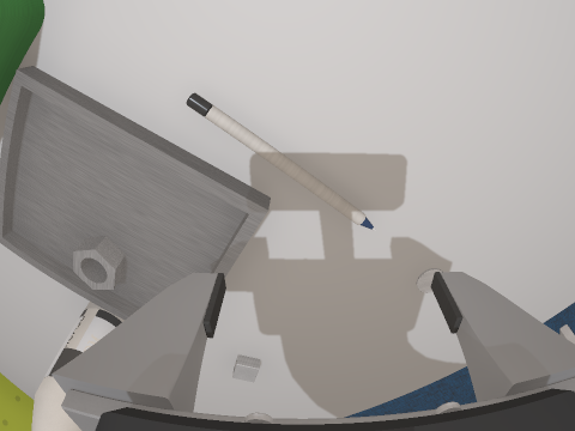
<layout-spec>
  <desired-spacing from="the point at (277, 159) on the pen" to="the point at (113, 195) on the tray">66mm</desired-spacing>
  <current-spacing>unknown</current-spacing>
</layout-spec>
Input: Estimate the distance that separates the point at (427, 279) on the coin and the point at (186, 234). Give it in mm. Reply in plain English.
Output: From the point at (427, 279) on the coin to the point at (186, 234) it is 159mm.
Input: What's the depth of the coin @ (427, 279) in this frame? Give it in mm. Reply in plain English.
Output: The z-distance from the camera to the coin @ (427, 279) is 215mm.
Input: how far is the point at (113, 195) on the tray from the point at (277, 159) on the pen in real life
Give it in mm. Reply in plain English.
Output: Going straight from the point at (277, 159) on the pen to the point at (113, 195) on the tray covers 104mm.
